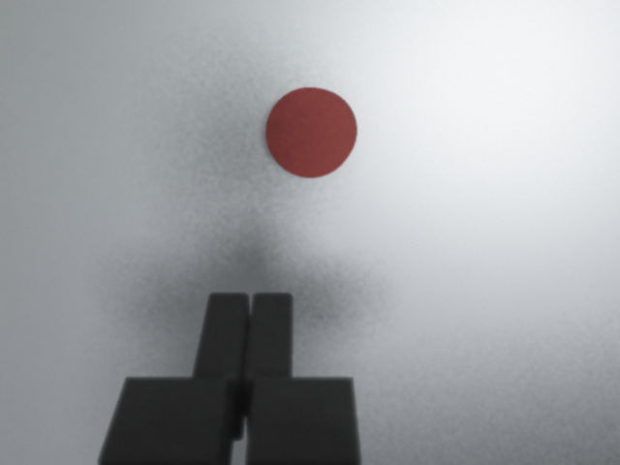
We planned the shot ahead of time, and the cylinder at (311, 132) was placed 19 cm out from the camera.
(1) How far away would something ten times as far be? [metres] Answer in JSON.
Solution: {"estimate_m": 1.9}
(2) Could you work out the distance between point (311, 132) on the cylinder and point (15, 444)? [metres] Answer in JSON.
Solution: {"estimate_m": 0.193}
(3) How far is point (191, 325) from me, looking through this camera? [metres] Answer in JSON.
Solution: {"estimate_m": 0.231}
